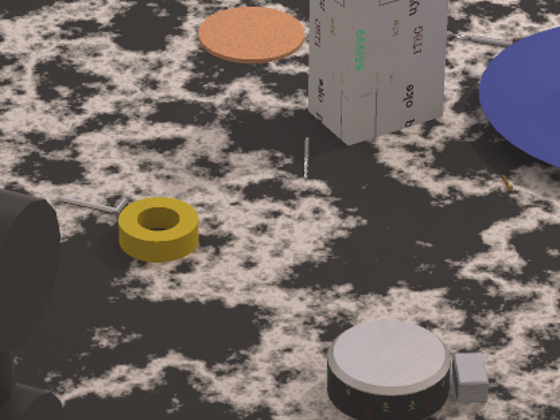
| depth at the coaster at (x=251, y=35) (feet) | 7.3 |
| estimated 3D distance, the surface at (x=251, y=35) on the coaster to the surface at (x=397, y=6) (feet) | 0.7 |
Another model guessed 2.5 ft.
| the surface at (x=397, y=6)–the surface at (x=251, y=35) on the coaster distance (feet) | 0.7 |
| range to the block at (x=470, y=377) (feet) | 6 |
